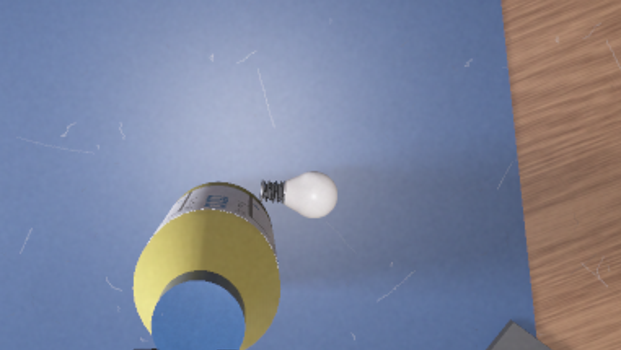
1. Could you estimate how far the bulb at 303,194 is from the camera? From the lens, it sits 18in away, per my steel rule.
18in.
